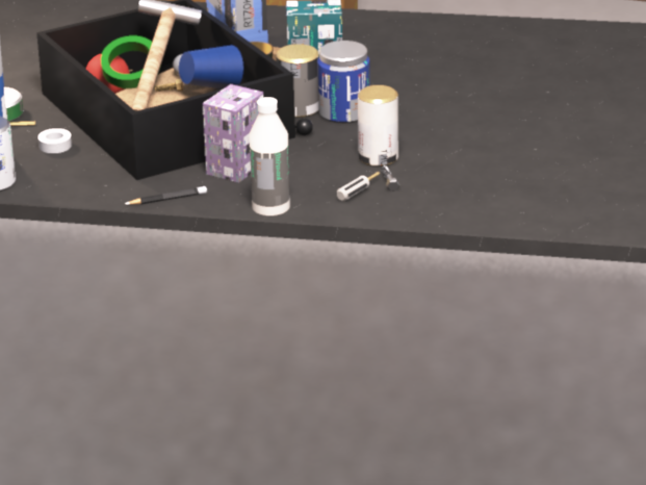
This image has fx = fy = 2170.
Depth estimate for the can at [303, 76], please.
Around 374 cm

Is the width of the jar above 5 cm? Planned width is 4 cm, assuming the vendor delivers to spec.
Yes

